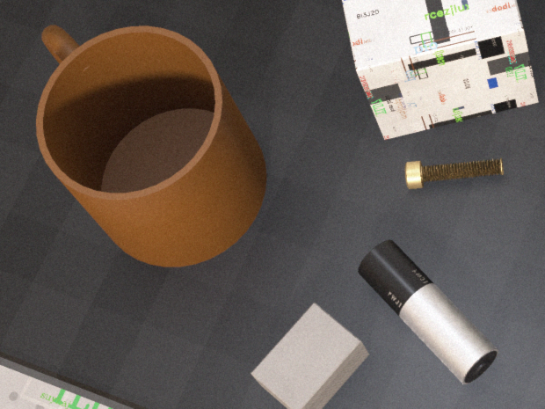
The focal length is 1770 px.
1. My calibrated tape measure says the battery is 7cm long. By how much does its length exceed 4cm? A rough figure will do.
3cm
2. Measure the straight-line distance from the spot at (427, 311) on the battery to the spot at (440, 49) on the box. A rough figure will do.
Approx. 11cm
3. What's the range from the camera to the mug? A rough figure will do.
Approx. 80cm
